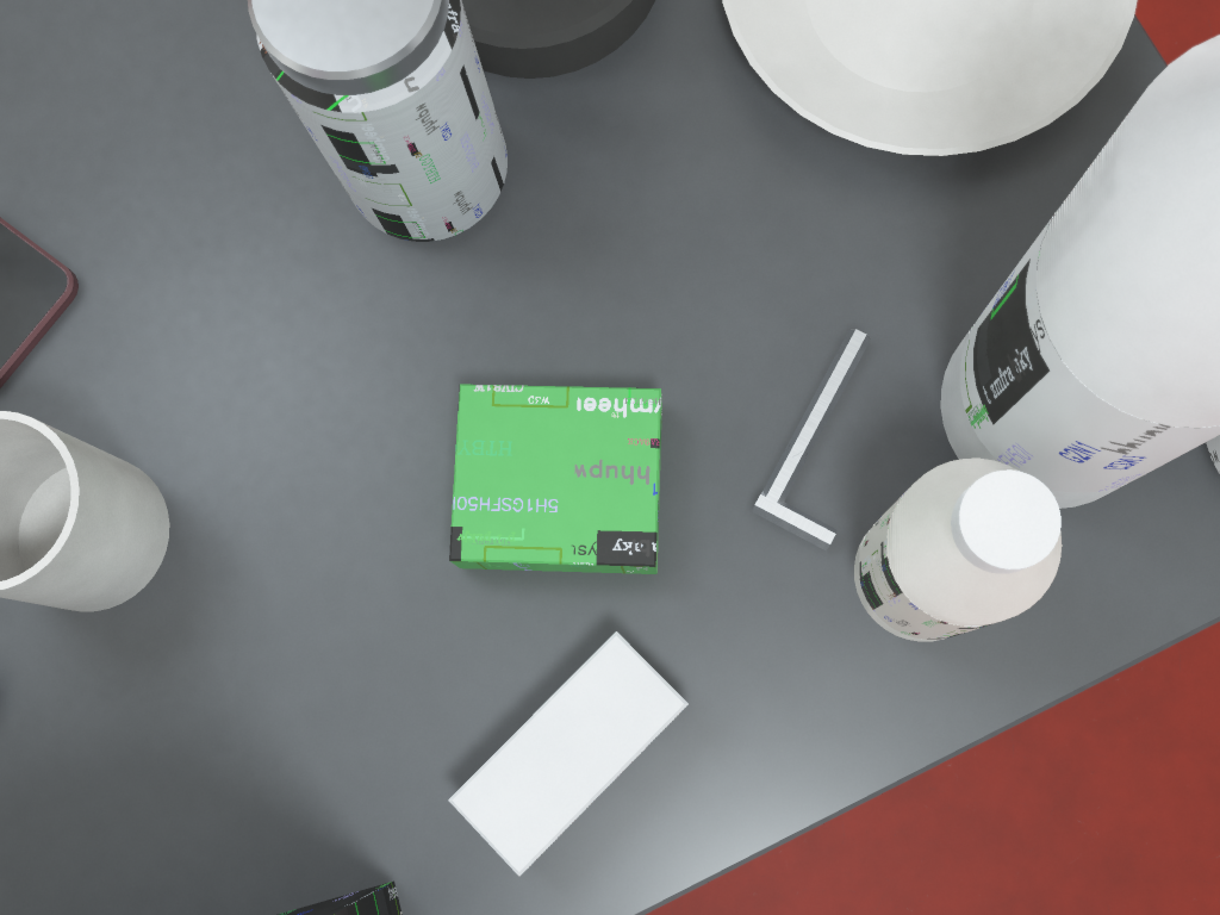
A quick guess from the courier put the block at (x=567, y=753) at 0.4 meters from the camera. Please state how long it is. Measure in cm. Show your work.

Depth ≈ 50.6 cm
Edges: (483, 838), (653, 669)
Size in pixels = sqrt((653 - 483)^2 + (838 - 669)^2) = 240 px
Focal length ≈ 1330 px
Real size = depth * size in pixels / focal length = 50.6 * 240 / 1330 = 9.1 cm
